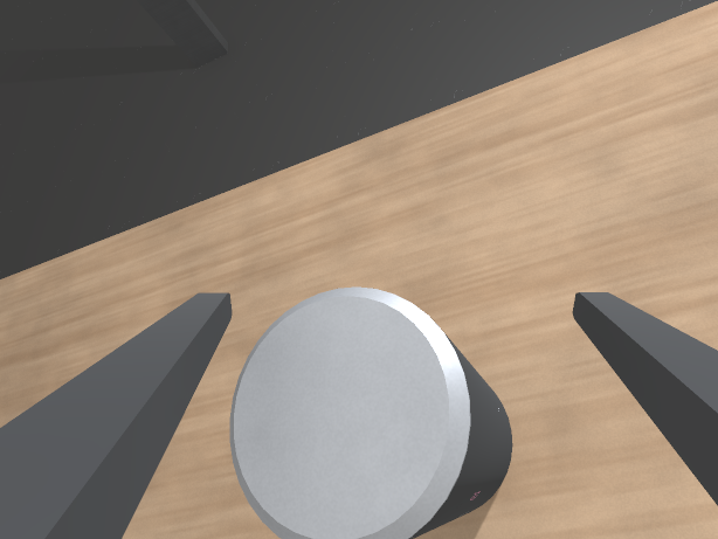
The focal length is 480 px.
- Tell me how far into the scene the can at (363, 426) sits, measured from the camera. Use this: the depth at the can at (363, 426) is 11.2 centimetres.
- 11.2 centimetres
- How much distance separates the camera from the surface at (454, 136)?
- approximately 27.6 centimetres
